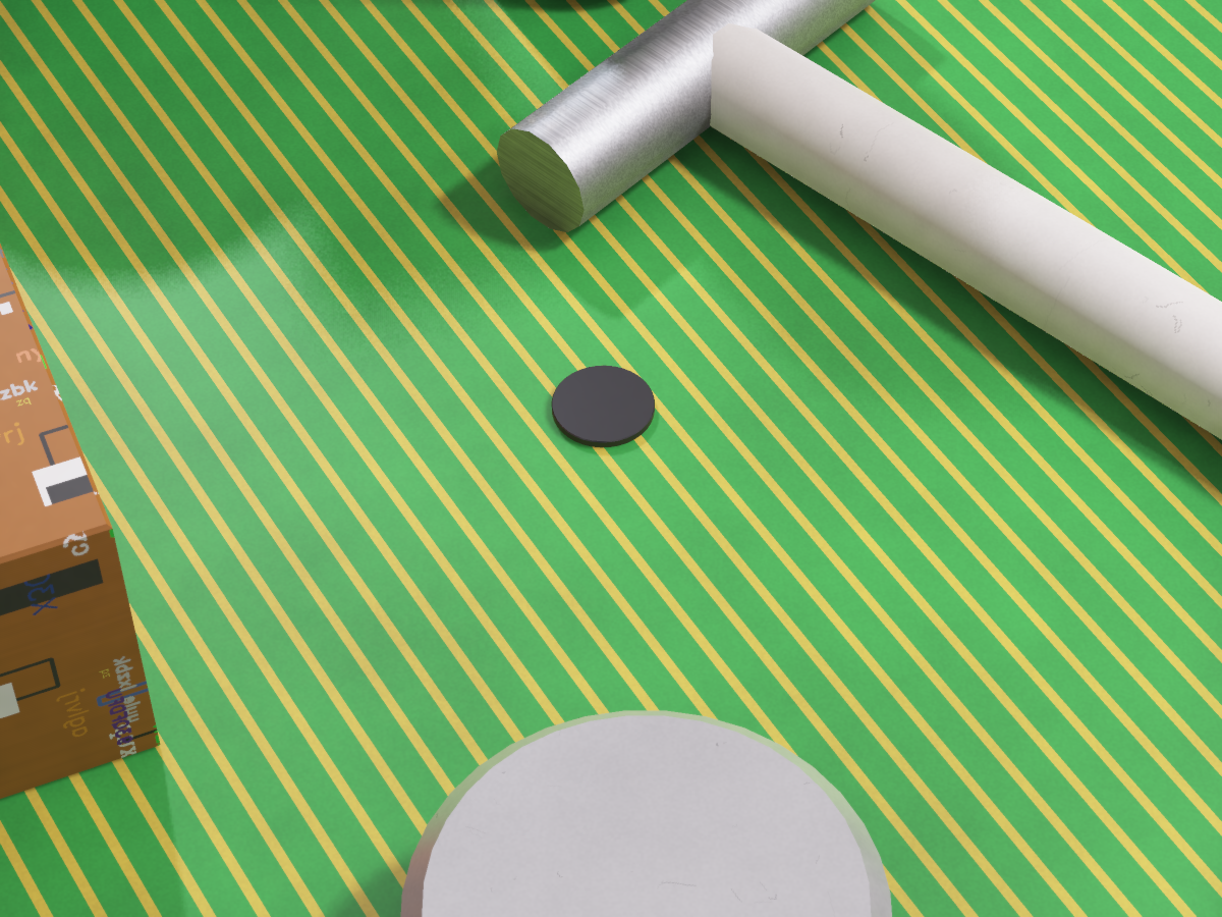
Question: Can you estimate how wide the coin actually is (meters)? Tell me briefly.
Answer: Something like 0.02 m.

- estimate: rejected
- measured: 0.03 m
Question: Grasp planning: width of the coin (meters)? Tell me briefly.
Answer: It's 0.03 m, as stated.

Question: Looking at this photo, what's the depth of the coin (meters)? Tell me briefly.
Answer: 0.83 m from the camera.

